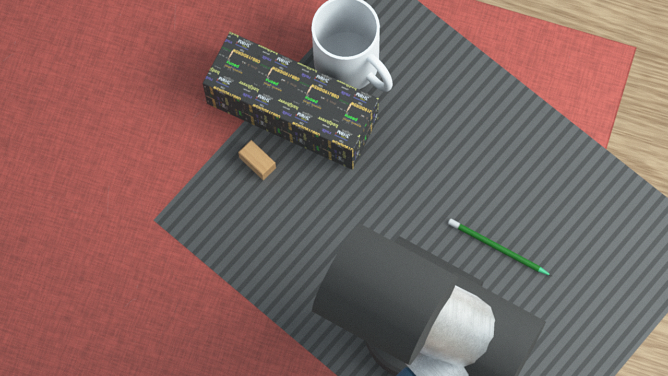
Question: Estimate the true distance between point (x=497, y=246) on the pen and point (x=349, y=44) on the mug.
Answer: Looks like 1 ft.

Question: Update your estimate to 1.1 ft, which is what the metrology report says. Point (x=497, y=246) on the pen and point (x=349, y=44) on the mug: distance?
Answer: 1.1 ft

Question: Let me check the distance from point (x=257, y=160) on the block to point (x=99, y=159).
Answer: Straight line: 0.7 ft.

